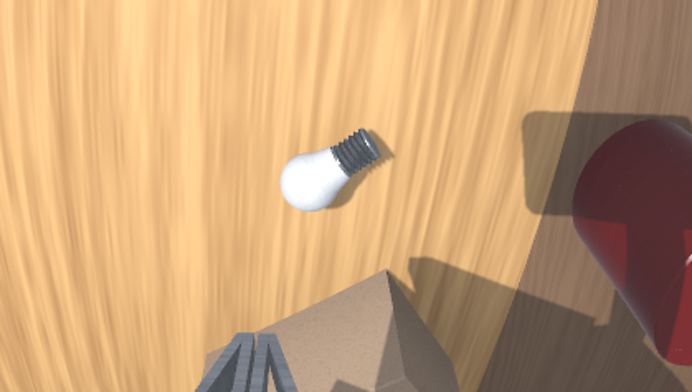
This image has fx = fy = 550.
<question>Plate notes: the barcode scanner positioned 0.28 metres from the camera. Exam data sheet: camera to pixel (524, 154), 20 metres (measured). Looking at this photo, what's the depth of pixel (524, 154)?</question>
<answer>About 0.193 metres, going by the photo. Is 20 metres a typo?</answer>
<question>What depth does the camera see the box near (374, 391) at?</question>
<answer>0.165 metres</answer>
